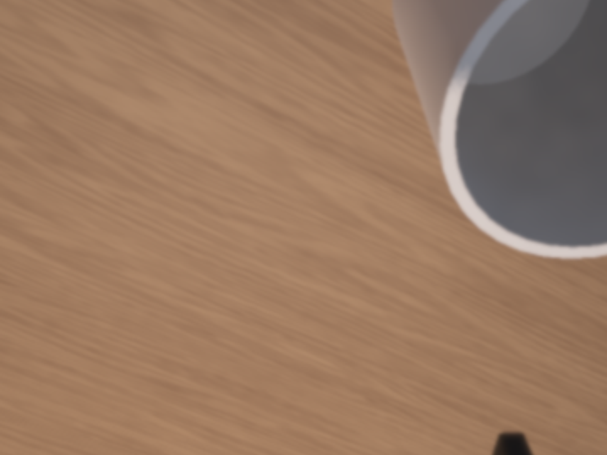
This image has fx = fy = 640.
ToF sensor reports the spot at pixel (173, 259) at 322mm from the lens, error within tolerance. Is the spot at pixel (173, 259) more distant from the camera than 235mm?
Yes.
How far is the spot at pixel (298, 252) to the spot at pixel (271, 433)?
~140mm.
